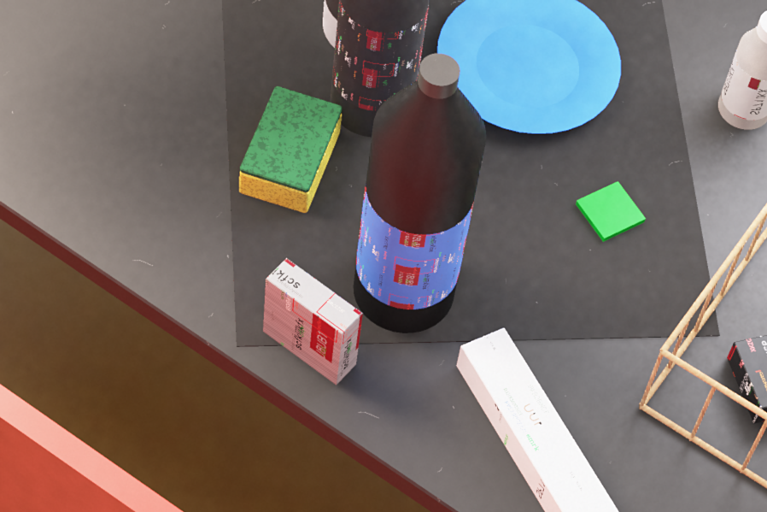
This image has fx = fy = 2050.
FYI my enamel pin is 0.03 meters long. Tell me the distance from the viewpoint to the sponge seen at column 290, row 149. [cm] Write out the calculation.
True size ≈ 10.3 cm
Edge pixels: (268, 201), (311, 96)
Size in the image = √((311 - 268)² + (201 - 96)²) = 113 px
Distance = focal length · true size / size in the image = 2050 · 10.3 / 113 = 186.9 cm
